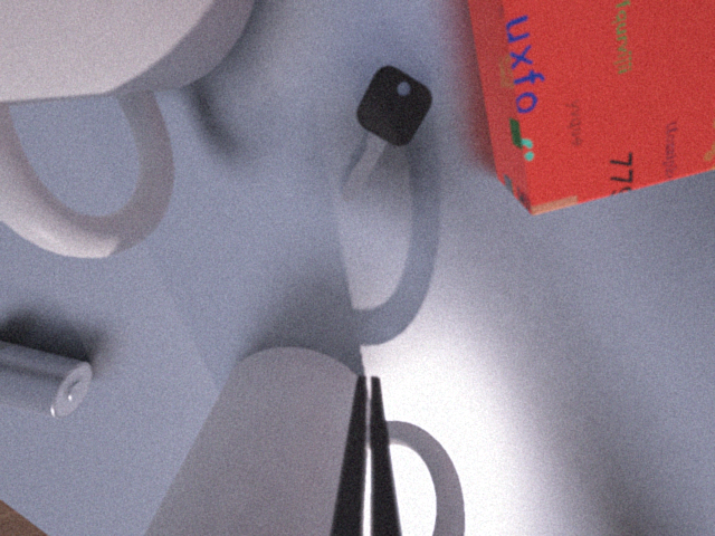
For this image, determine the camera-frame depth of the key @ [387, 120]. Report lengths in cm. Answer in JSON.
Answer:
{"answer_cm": 12.9}
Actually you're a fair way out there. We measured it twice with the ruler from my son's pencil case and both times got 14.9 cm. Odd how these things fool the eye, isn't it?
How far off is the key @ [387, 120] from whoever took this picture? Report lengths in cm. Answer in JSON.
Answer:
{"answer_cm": 14.9}
